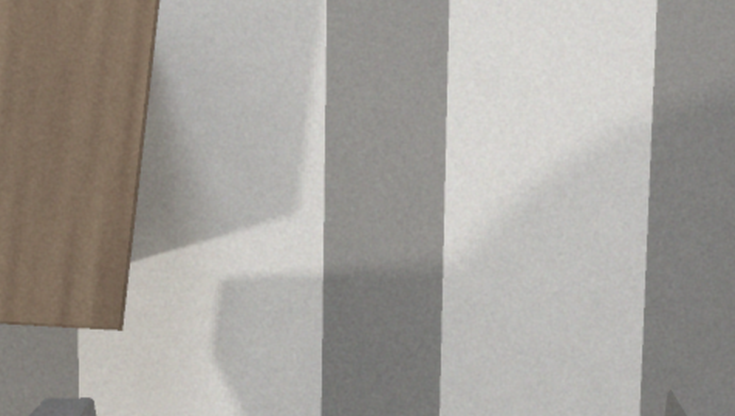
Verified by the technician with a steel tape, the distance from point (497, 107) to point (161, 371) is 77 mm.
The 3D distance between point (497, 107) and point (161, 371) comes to 77 mm.
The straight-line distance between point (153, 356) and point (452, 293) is 55 mm.
